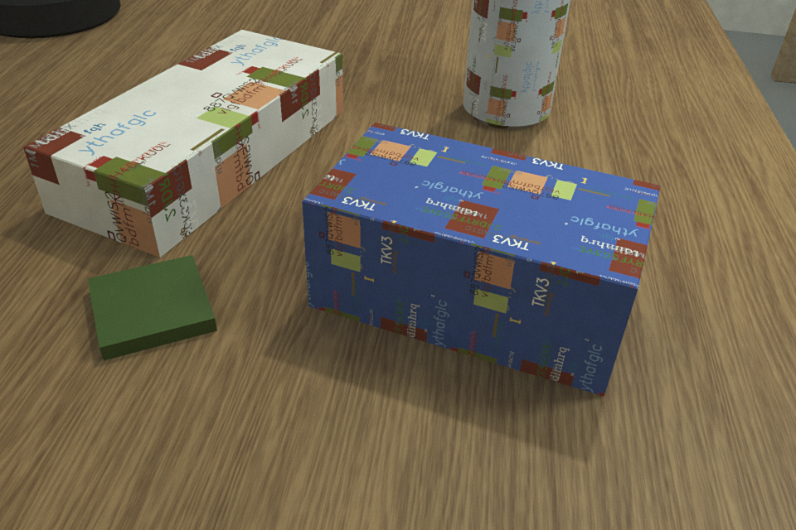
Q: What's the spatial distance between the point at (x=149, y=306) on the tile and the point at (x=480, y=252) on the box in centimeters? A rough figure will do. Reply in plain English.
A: Looks like 17 centimeters.
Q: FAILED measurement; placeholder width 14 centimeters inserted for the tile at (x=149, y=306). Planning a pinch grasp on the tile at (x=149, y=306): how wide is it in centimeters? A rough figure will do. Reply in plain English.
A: Around 6 centimeters, I'd say.
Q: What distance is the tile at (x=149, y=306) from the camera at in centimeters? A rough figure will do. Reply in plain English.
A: About 37 centimeters from the camera.
